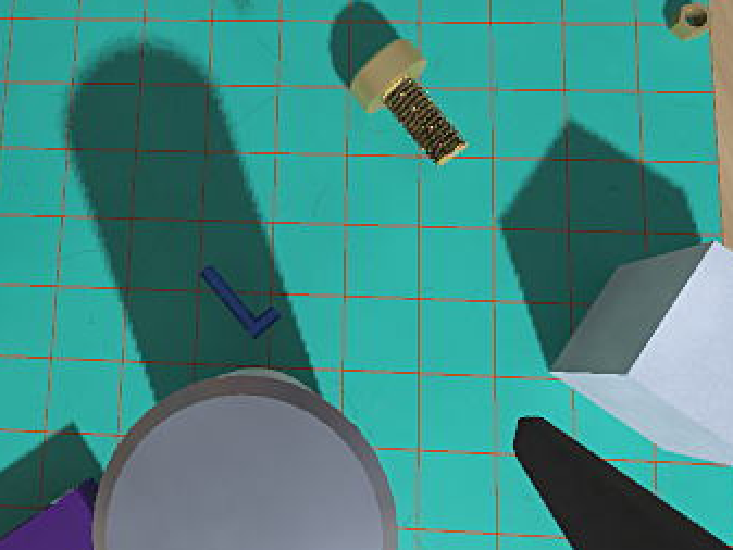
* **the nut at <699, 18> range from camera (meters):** 0.29
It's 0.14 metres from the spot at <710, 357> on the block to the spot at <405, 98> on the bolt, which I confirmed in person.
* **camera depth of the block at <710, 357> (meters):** 0.22
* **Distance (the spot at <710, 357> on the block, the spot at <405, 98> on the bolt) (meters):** 0.14
